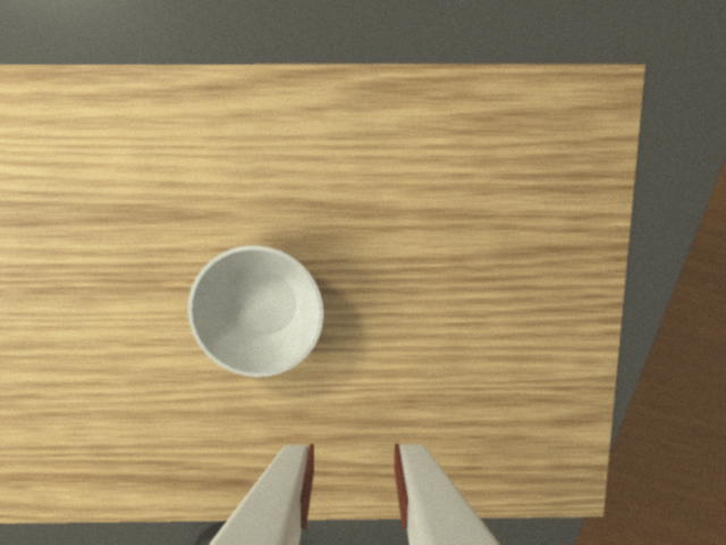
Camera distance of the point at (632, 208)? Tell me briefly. Close to 374 mm.
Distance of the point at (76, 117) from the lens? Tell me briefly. It's roughly 356 mm from the lens.
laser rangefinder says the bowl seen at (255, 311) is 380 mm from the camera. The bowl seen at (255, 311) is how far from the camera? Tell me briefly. 380 mm from the camera.
